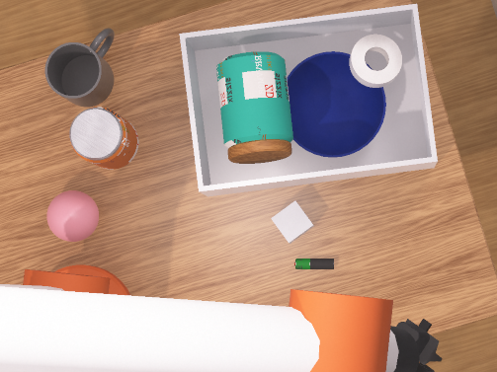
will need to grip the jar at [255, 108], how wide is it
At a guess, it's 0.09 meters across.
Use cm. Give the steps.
Distance from the camera ≈ 214.6 cm
Edge pixels: (220, 111), (289, 103)
Apparent size = √((289 − 220)² + (111 − 103)²) = 69 px
Focal length ≈ 1710 px
Real size = distance from the camera × apparent size ÷ focal length = 214.6 × 69 ÷ 1710 = 8.7 cm
